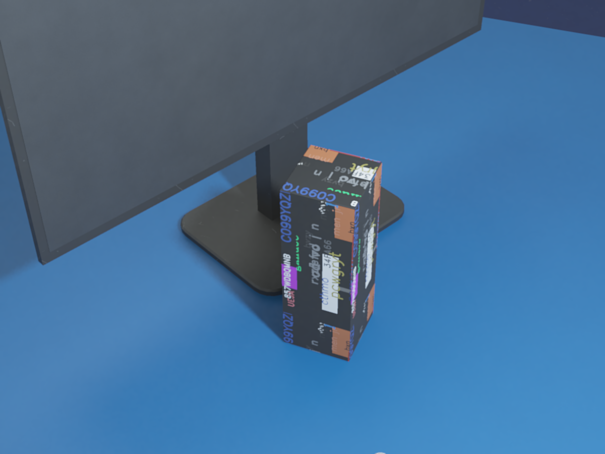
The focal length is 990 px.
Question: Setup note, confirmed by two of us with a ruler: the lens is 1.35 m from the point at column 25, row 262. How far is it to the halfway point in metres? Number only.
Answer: 0.675

